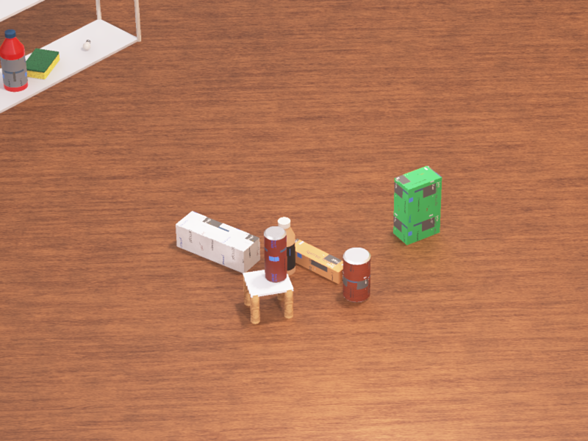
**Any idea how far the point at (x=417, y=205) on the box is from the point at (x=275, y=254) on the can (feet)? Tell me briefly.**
Close to 1.5 ft.

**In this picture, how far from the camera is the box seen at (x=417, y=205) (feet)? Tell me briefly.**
15.9 ft.

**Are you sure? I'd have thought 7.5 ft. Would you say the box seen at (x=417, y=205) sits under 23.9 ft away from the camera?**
yes

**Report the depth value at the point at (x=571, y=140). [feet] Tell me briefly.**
It's about 17.3 ft away.

